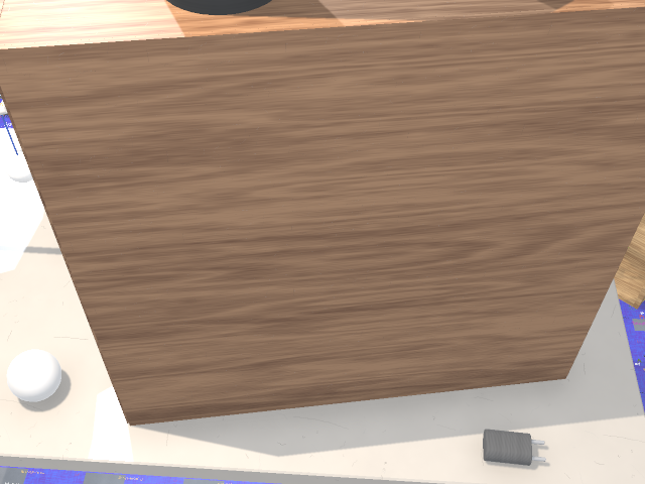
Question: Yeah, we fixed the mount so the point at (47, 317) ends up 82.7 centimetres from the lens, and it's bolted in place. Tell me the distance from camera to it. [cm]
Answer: According to the information above, 82.7 centimetres.

